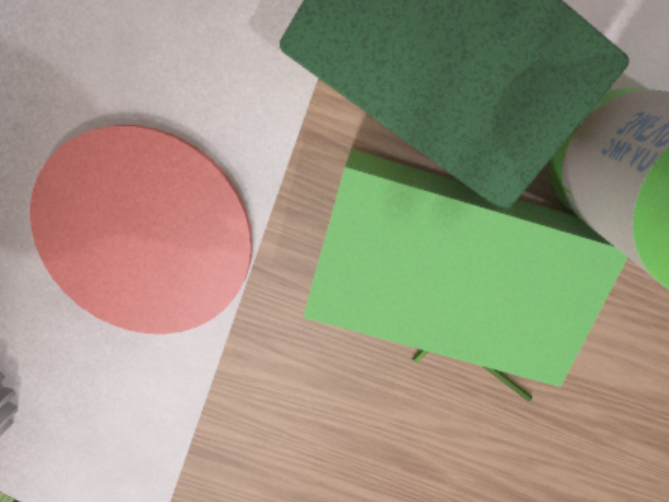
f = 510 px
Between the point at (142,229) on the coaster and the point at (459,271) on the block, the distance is 12.6 cm.
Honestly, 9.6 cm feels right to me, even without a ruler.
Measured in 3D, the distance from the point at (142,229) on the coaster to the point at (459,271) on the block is 12.6 cm.
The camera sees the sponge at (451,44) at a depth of 14.8 cm.
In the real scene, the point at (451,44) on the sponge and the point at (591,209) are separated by 6.6 cm, point to point.
